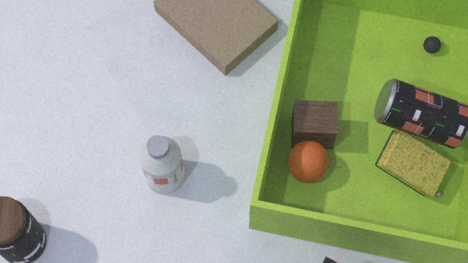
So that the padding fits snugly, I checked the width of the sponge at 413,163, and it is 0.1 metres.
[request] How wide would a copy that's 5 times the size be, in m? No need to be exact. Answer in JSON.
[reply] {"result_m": 0.5}
